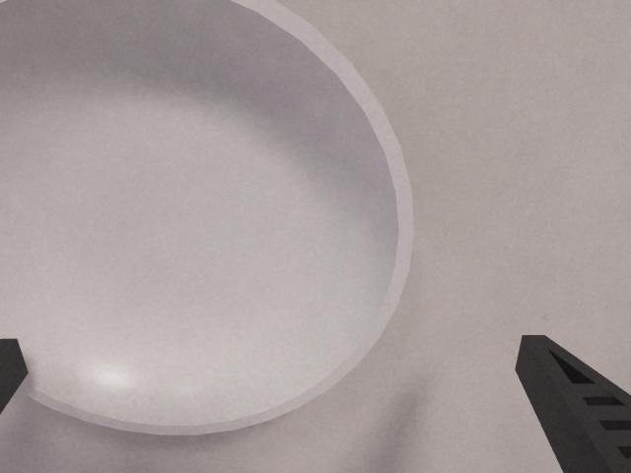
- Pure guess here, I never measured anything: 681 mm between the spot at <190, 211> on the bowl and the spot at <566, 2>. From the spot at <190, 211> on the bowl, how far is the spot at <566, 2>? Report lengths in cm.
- 8.9 centimetres
